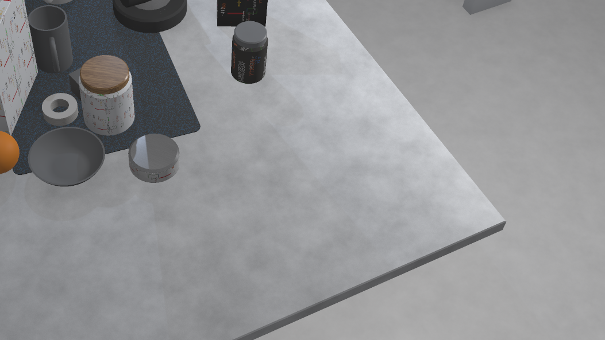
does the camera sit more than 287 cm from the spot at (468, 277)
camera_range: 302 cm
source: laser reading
Yes
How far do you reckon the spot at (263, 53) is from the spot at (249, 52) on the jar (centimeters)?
4 cm
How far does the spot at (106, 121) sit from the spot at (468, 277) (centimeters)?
Straight line: 161 cm.
